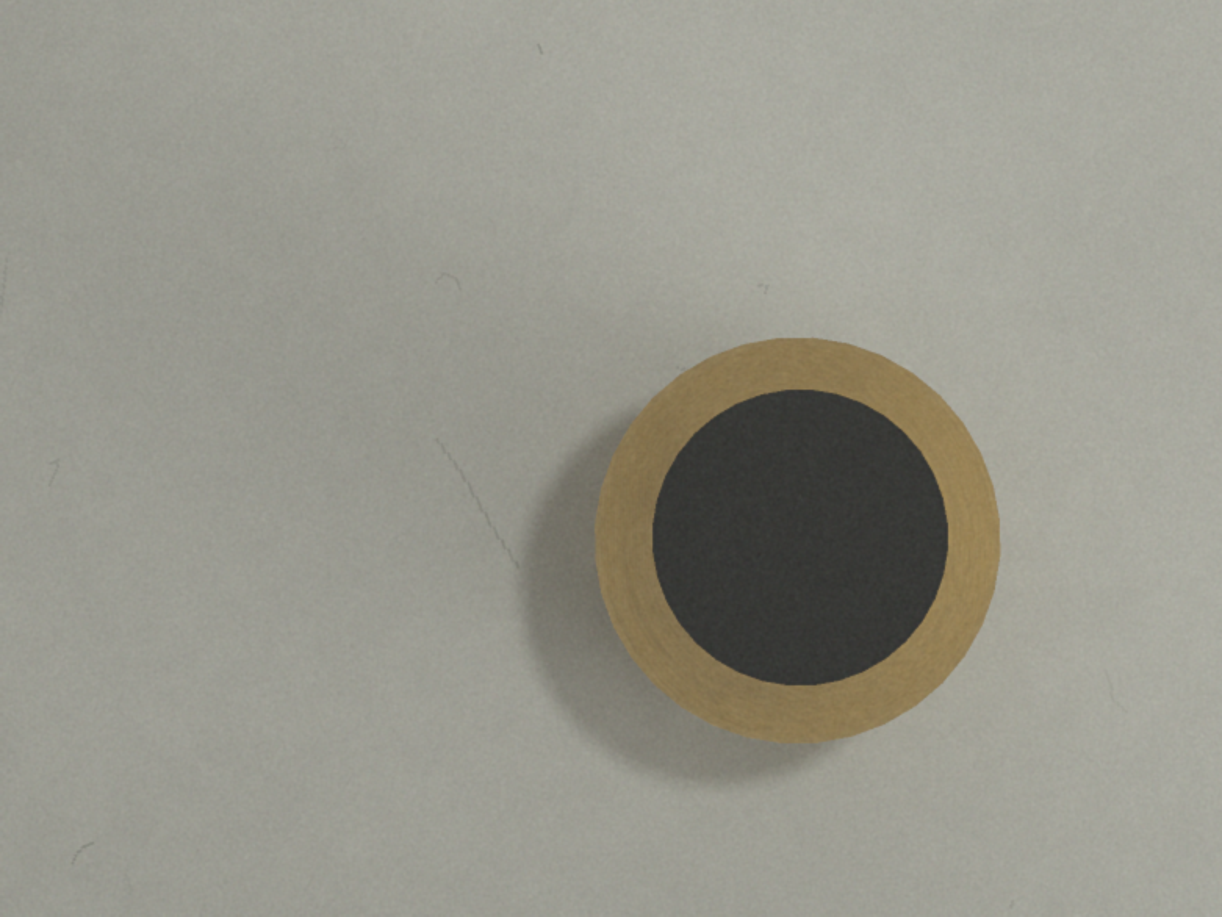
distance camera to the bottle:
45.9 cm
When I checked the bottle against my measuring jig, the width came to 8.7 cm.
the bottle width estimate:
8.7 cm
